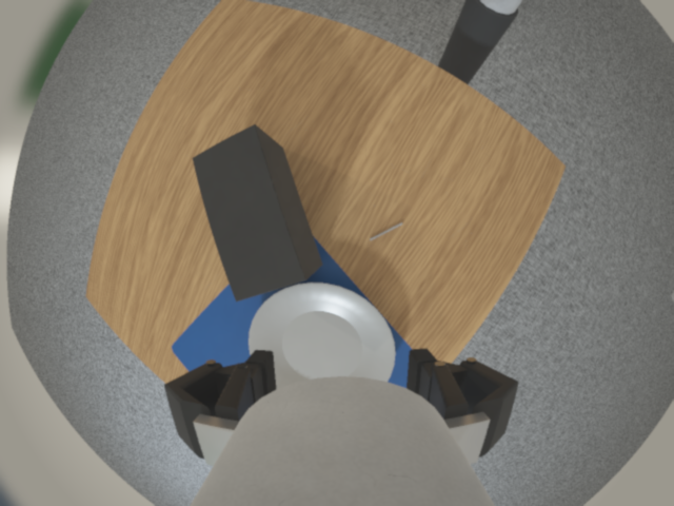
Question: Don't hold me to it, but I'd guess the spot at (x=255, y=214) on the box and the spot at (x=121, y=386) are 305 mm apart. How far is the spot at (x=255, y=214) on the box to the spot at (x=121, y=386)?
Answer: roughly 2407 mm

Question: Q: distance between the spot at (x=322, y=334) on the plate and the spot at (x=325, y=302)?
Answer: That's roughly 49 mm.

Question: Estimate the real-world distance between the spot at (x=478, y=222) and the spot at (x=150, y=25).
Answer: Approximately 2480 mm.

